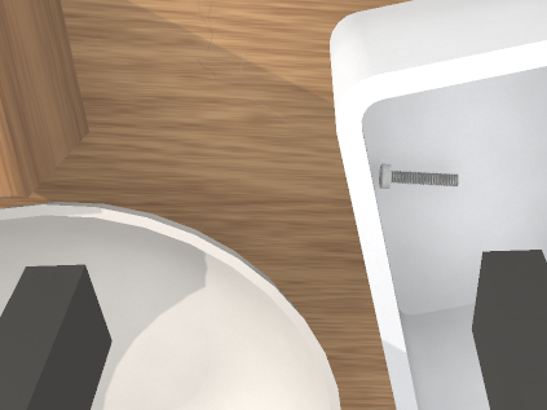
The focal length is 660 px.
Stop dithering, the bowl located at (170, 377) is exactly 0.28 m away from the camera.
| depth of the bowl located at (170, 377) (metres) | 0.28 |
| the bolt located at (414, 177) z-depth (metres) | 0.23 |
